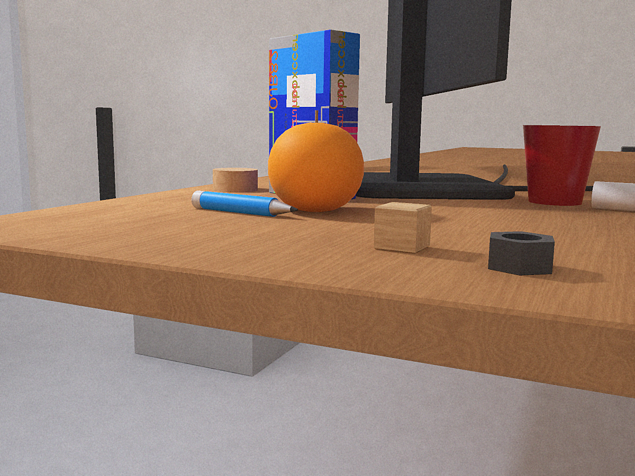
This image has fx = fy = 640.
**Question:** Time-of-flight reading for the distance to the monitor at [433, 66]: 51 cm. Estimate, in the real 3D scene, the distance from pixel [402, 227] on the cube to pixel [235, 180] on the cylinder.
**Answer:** approx. 26.2 cm

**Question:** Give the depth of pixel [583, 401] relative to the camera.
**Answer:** approx. 128.3 cm

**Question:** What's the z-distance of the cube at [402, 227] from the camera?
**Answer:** approx. 28.9 cm

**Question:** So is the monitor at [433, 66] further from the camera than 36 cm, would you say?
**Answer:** yes

